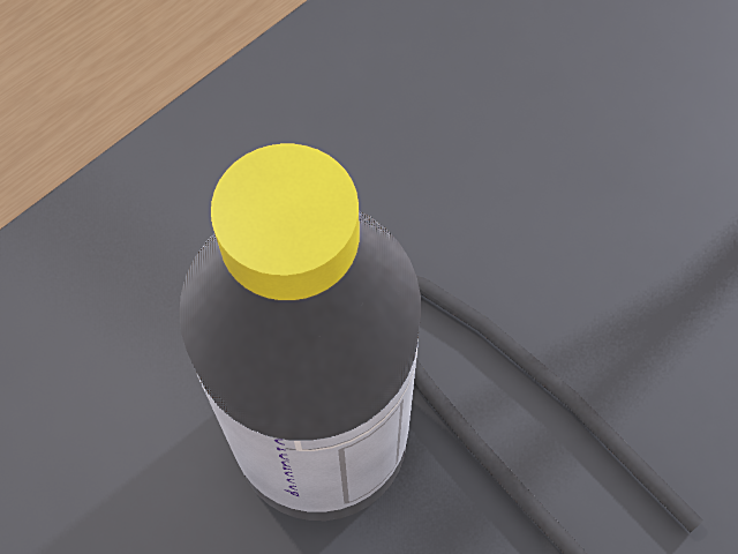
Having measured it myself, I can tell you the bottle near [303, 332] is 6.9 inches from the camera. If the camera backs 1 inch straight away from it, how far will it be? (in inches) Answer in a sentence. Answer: Going by the figure you gave, it's 7.9 inches.
